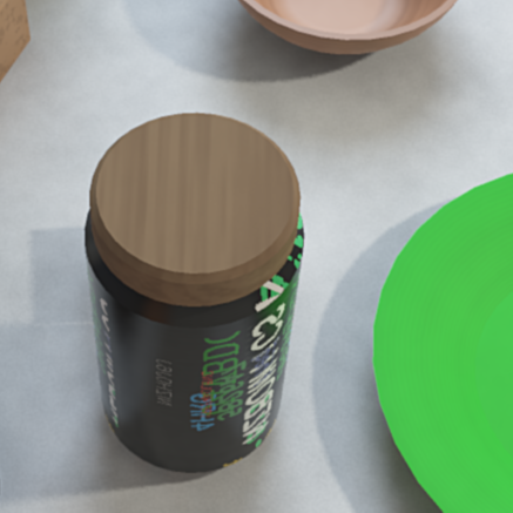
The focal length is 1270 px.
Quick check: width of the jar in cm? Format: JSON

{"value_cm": 5.8}

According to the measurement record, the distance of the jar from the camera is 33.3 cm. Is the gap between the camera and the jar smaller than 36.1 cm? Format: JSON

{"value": true}

